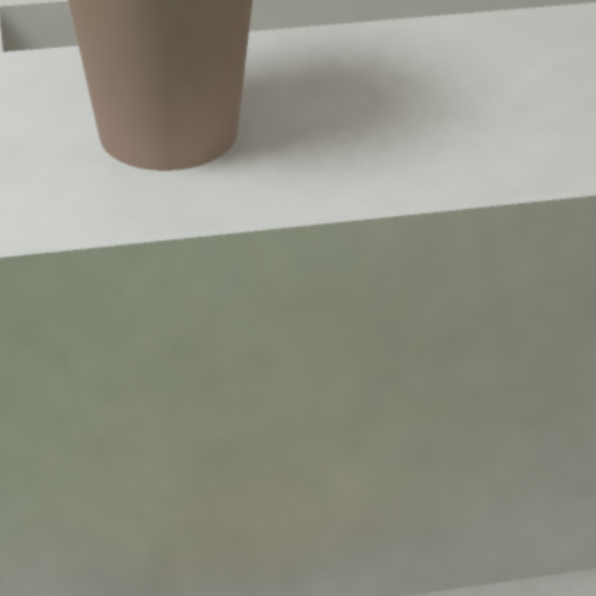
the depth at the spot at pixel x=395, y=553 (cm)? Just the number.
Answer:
88.4
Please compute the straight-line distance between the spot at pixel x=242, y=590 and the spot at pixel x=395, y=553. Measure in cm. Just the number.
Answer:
7.3
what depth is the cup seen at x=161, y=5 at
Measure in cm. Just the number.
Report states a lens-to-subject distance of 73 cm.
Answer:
73
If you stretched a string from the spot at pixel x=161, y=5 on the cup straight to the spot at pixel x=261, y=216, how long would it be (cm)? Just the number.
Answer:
9.5
